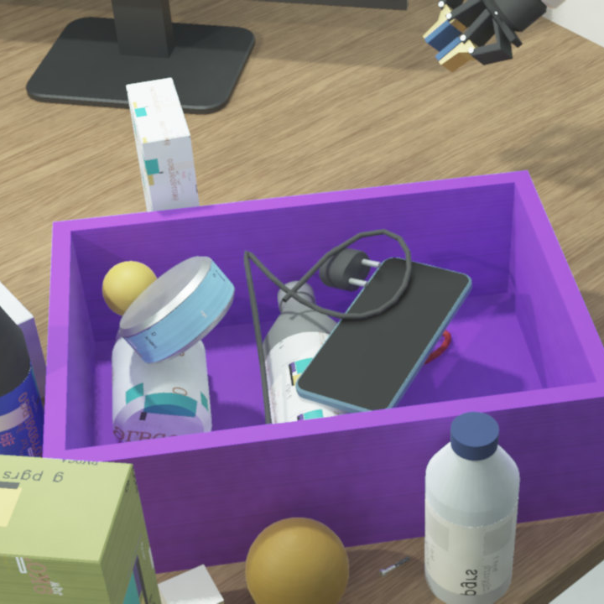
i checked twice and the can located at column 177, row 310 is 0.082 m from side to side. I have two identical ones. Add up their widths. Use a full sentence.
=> It works out to 0.164 m.
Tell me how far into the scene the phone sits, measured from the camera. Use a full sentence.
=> Seen from the camera, the phone lies at a depth of 0.958 m.
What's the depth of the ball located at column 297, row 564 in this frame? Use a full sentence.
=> The distance between the lens and the ball located at column 297, row 564 is 0.833 m.
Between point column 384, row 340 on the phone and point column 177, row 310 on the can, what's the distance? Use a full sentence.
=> As the crow flies, point column 384, row 340 on the phone to point column 177, row 310 on the can is 0.155 m.
